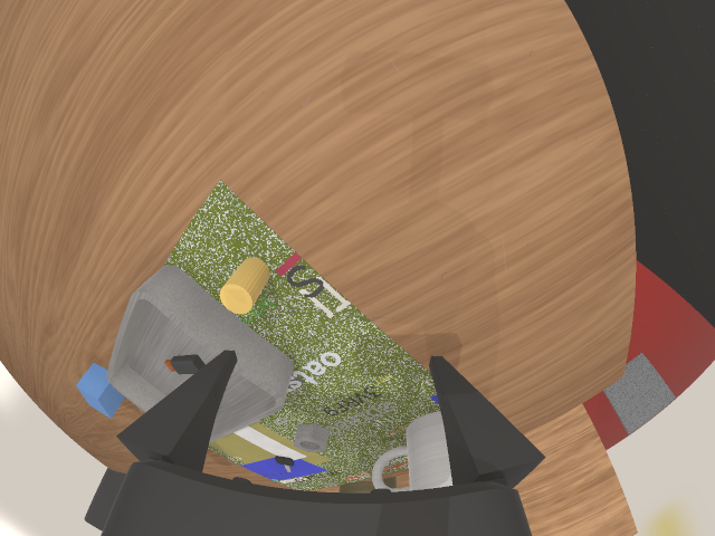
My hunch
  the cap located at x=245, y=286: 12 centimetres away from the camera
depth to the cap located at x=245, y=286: 13.7 centimetres
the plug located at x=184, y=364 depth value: 19.7 centimetres
